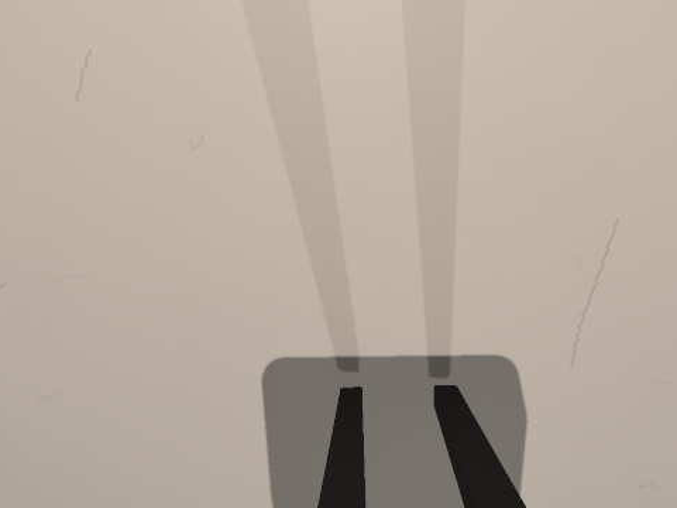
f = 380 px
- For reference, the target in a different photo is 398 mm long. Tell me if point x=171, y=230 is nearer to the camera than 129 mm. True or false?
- true
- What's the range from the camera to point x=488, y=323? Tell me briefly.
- It's about 98 mm away.
